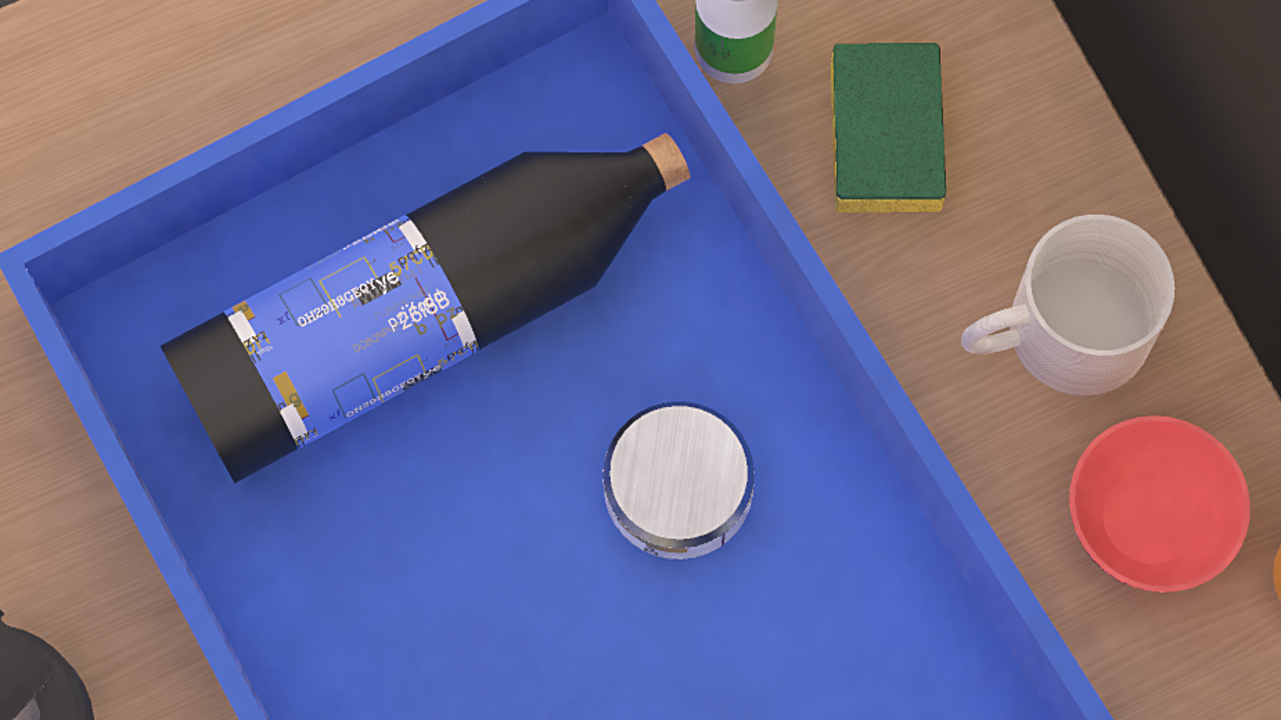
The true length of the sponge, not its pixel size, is 0.1 metres.
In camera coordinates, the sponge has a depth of 1.66 metres.
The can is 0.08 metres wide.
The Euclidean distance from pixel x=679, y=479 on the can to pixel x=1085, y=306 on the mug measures 0.25 metres.
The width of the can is 0.08 metres.
